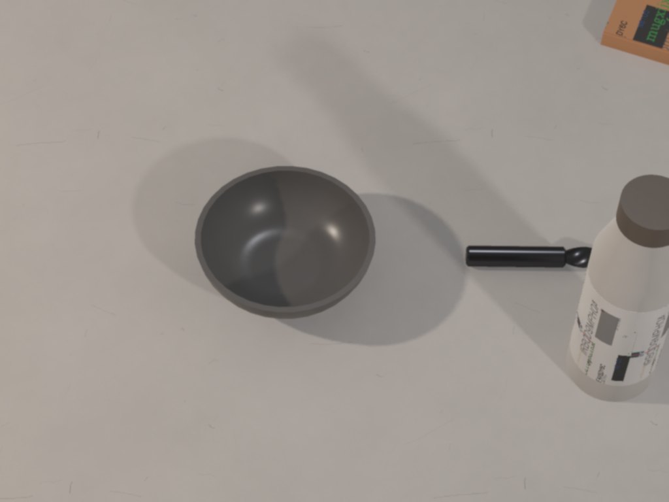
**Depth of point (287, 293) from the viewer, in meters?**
0.86 m.

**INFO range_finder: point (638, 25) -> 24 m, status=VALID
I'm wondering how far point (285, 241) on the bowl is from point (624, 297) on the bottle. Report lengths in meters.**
Somewhere around 0.2 m.

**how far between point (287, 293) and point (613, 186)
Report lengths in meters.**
I get 0.19 m.

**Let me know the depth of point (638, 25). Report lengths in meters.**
24 m can't be right. It looks like about 0.96 m.

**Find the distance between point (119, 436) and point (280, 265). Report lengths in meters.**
It comes to 0.12 m.

